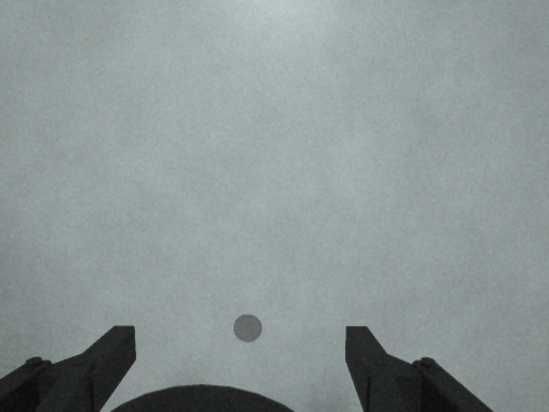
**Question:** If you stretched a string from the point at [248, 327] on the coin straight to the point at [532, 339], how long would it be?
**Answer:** 22.3 cm

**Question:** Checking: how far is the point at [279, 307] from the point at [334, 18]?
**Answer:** 21.7 cm

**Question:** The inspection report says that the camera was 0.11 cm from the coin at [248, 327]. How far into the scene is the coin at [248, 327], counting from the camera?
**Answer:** That 0.11 cm doesn't fit this picture. I'd estimate 29.3 cm.

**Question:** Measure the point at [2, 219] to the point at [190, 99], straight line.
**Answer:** 17 cm

